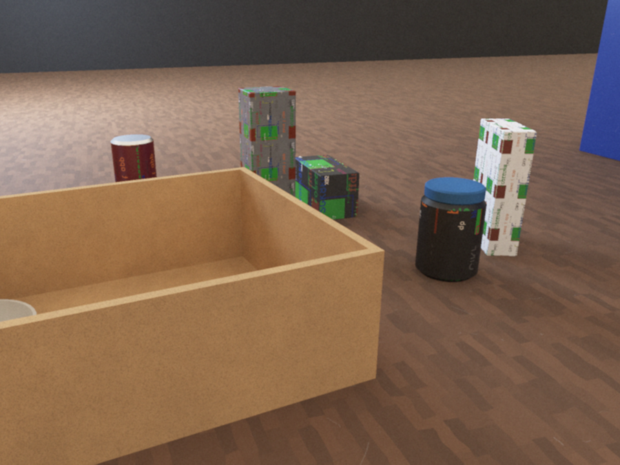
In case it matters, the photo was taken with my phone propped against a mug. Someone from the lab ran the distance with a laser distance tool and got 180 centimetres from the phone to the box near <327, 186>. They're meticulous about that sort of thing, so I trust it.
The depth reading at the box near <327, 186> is 180 centimetres.
